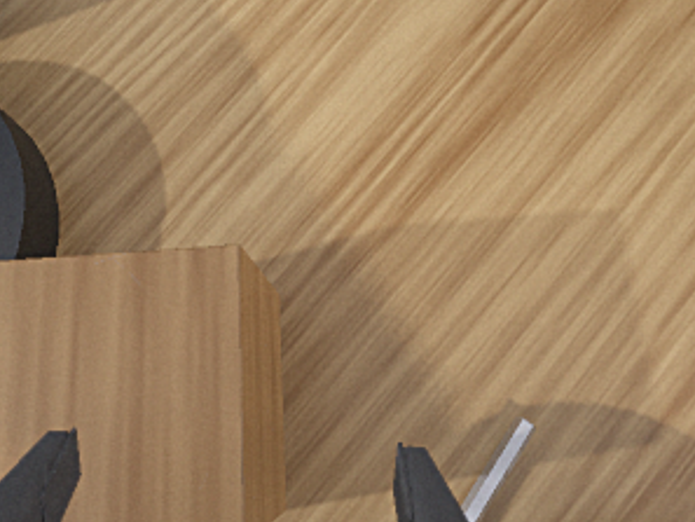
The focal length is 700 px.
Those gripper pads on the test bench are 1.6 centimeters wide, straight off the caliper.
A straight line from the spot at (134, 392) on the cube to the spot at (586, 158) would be 15.3 centimeters long.
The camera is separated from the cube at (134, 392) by 15.1 centimeters.
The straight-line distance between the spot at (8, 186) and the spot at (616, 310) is 18.5 centimeters.
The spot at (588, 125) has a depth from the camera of 22.6 centimeters.
